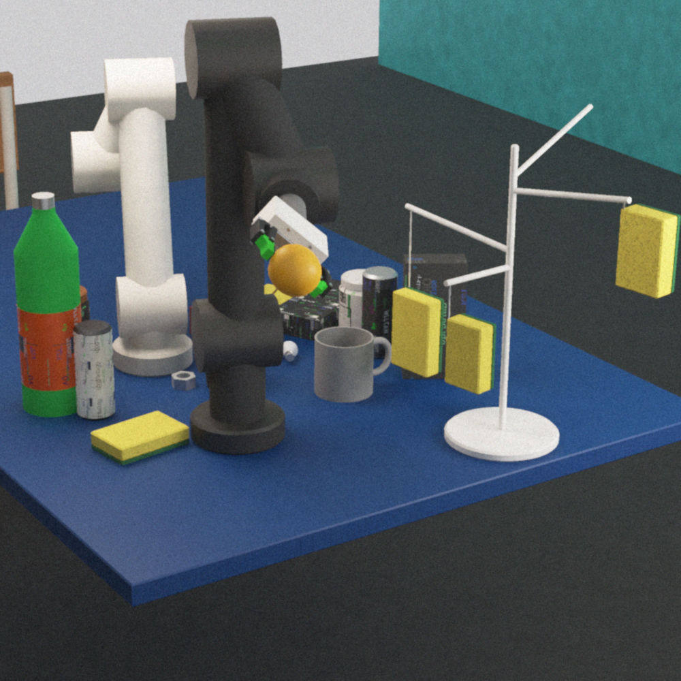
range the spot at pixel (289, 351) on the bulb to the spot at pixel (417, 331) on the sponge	0.29 meters.
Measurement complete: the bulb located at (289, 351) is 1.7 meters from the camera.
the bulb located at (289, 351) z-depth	1.7 meters.
